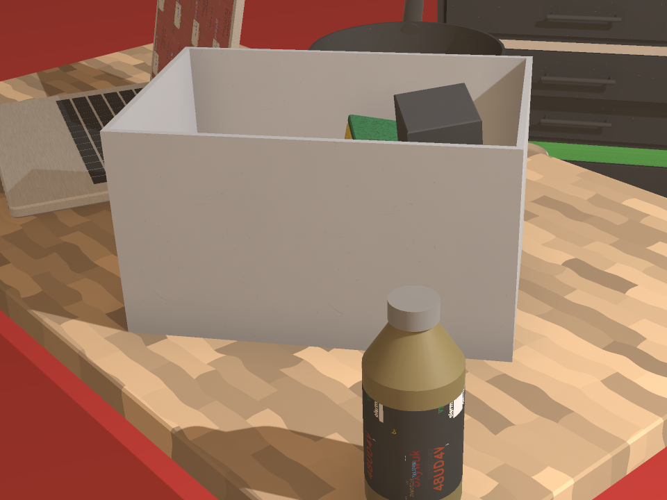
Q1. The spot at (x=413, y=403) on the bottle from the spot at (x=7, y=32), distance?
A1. ~414.8 cm

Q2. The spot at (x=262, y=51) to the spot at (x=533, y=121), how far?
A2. ~170 cm

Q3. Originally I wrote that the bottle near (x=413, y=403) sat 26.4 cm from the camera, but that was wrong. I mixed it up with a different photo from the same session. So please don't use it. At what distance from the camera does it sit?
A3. ~61.3 cm

